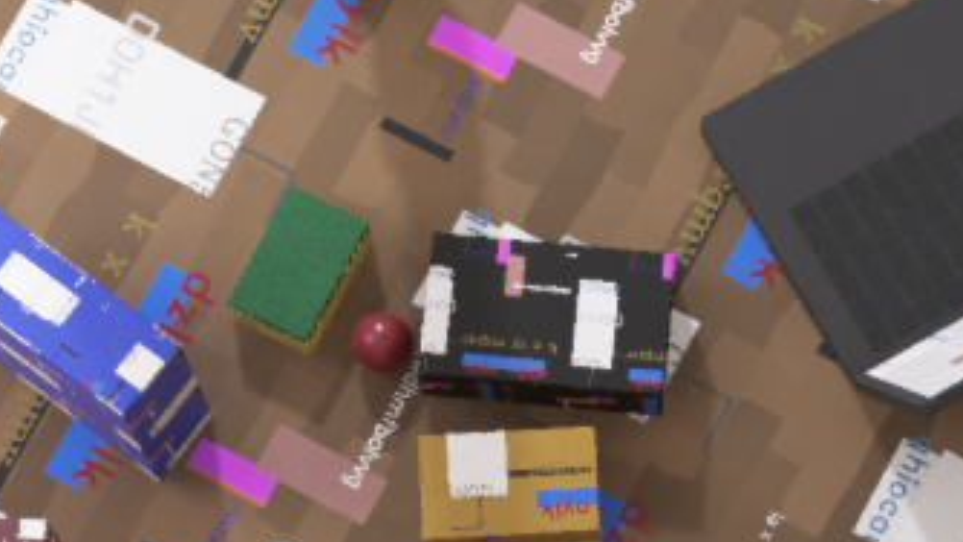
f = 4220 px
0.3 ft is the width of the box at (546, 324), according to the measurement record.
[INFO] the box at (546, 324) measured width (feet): 0.3
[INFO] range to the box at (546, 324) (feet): 7.8
